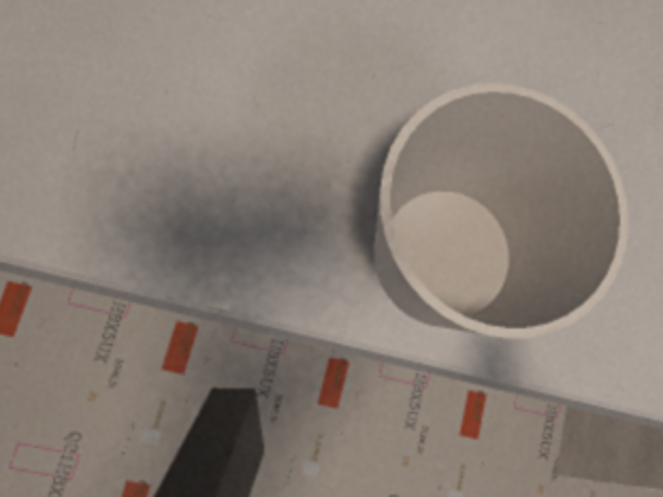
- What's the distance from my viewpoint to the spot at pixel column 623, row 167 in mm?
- 343 mm
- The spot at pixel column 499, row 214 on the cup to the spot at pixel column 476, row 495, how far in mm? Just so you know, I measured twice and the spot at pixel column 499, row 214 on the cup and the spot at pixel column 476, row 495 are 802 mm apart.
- 802 mm
